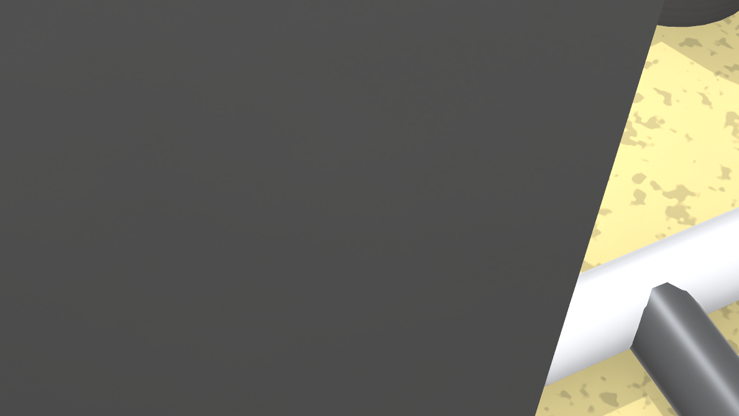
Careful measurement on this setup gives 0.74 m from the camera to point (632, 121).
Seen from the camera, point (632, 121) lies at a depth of 0.74 m.
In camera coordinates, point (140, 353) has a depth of 0.37 m.
